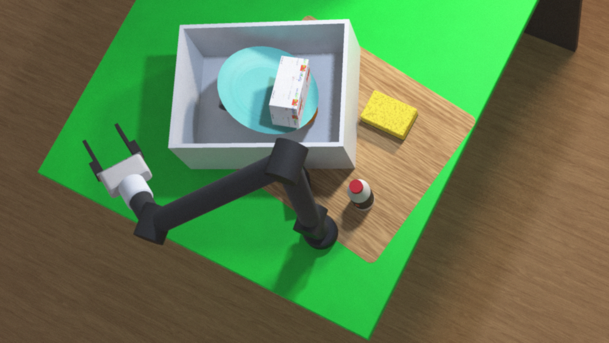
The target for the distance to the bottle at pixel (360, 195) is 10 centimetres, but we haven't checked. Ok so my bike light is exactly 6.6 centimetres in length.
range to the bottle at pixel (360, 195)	234 centimetres.
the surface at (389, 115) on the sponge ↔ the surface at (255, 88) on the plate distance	31 centimetres.
